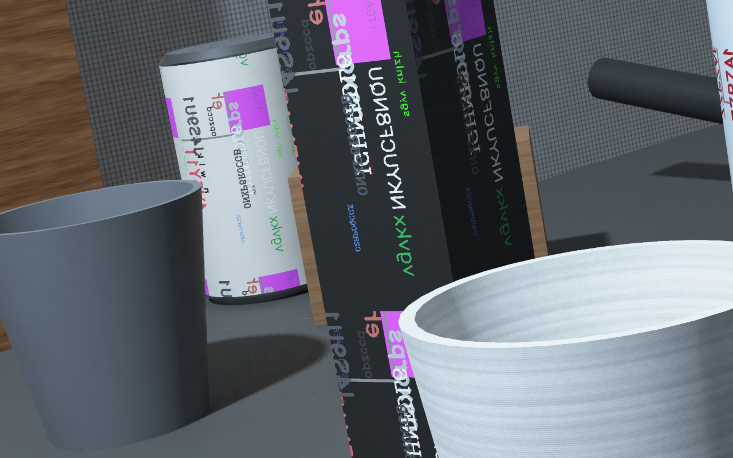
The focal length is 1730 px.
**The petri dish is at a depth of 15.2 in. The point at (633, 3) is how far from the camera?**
About 146.9 in

